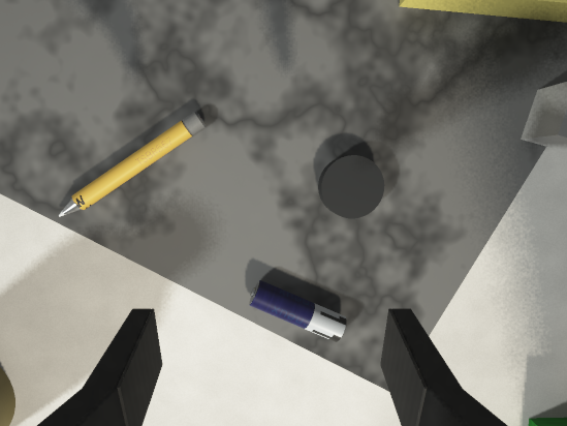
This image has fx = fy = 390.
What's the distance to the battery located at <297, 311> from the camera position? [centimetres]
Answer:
About 19.9 cm.
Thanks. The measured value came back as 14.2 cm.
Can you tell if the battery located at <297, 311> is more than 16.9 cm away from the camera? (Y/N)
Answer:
N.
